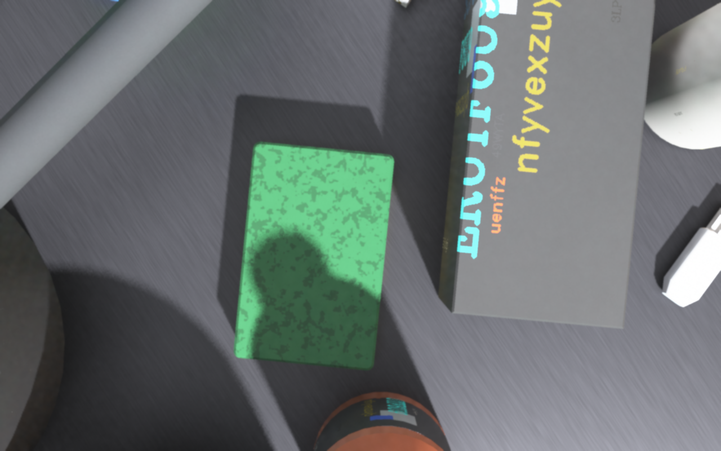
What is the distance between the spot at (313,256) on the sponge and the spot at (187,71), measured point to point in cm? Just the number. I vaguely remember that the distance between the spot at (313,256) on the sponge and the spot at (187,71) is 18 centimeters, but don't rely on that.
9.9
